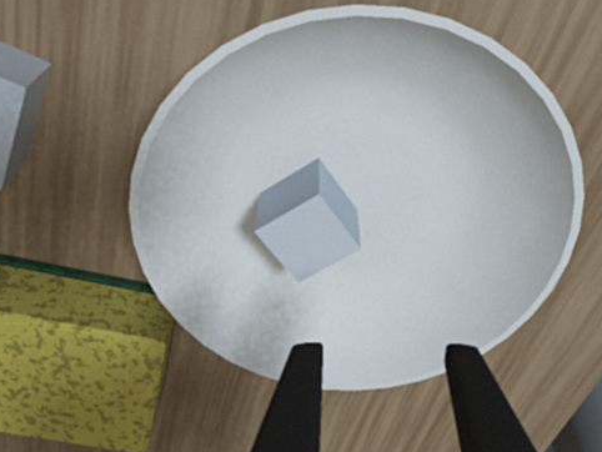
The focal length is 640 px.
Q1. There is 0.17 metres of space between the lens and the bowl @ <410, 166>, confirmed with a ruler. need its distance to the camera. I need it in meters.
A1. I'll go with the given 0.17 metres.

